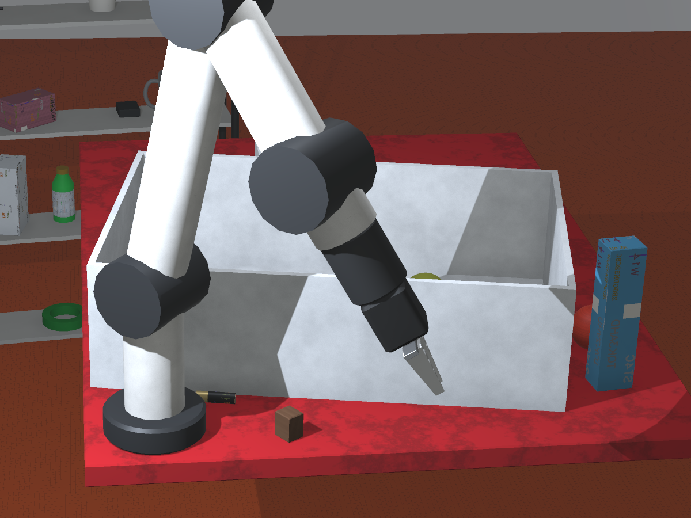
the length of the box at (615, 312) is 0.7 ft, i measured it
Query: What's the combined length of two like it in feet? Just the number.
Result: 1.4
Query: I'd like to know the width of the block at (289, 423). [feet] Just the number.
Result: 0.1
